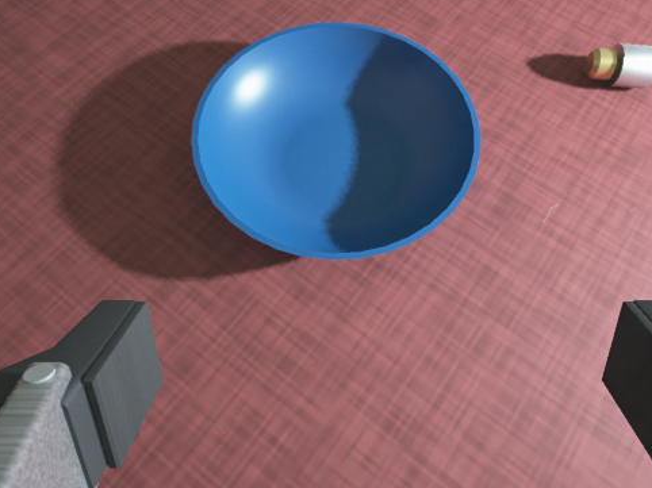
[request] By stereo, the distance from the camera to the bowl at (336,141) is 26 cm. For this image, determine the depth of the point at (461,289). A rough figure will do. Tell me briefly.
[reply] That's 23 cm.
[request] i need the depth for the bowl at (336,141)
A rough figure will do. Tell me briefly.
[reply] That's given as 26 cm.
